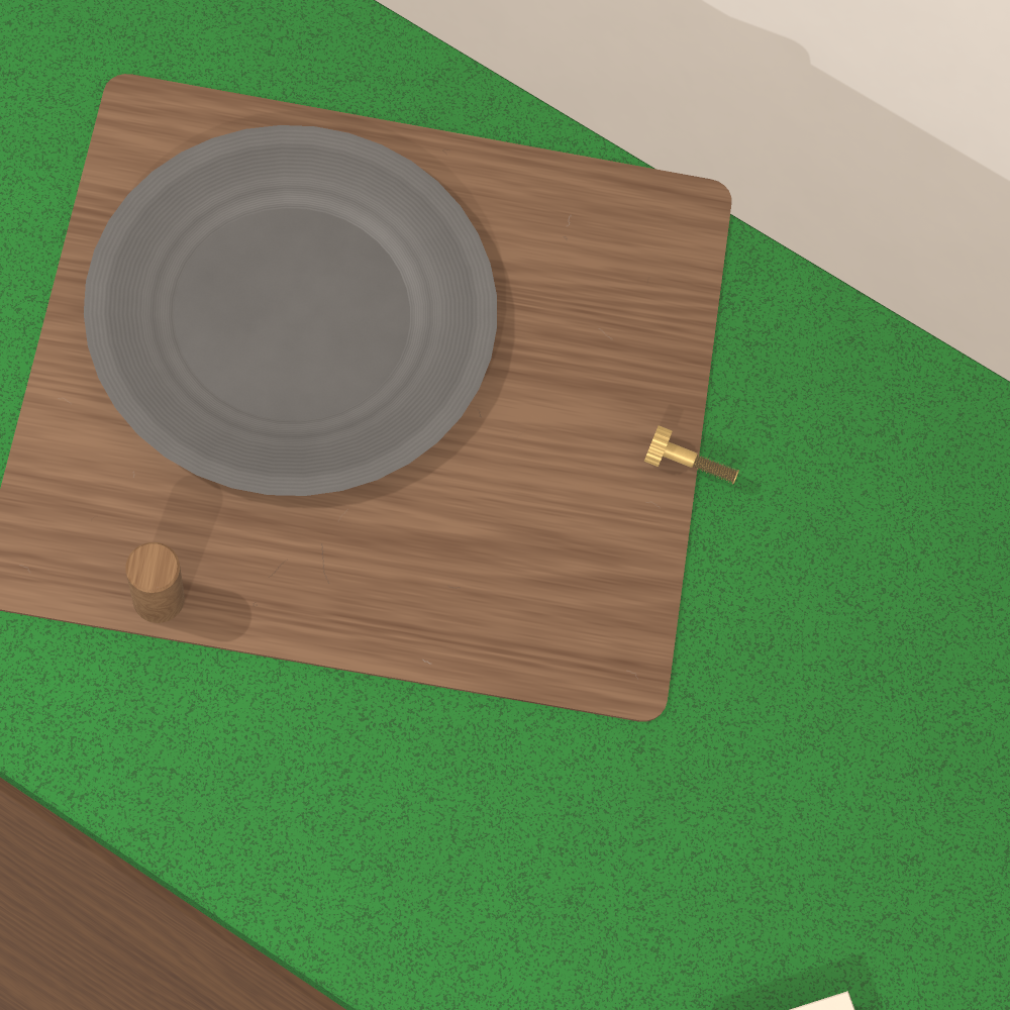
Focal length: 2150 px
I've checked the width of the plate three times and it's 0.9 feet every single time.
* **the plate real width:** 0.9 feet
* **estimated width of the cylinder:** 0.1 feet
